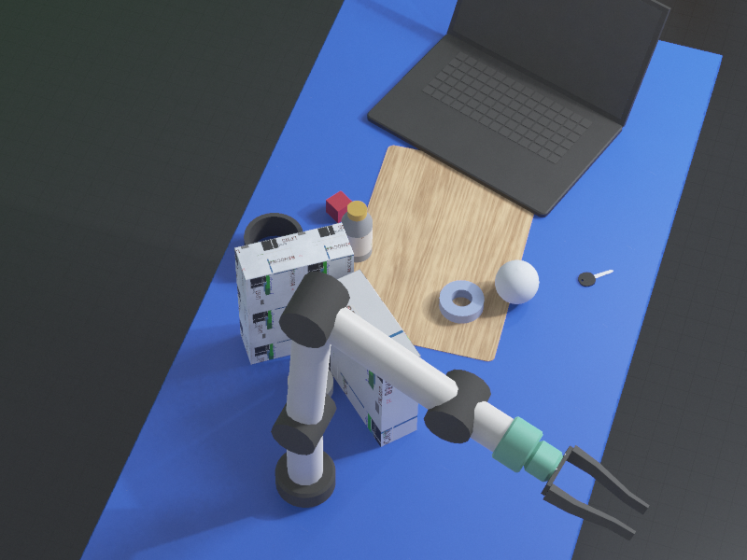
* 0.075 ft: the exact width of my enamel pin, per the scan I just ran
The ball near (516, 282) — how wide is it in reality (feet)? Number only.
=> 0.2
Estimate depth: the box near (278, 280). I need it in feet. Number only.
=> 9.1
